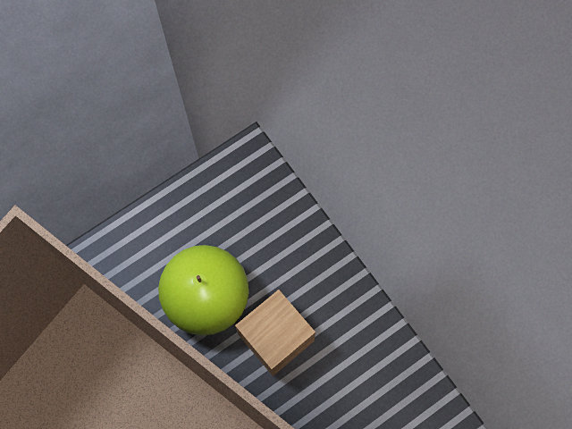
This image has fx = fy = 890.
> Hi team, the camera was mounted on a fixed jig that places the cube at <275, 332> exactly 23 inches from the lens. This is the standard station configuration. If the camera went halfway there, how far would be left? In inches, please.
11.5 inches
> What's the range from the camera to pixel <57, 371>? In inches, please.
24.1 inches
